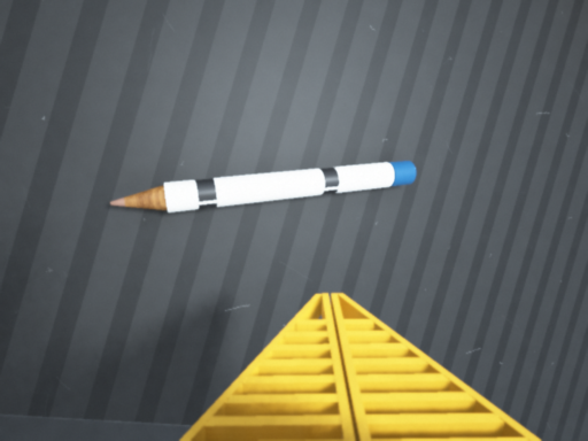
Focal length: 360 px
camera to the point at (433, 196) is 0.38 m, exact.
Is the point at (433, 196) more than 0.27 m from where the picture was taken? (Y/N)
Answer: Y
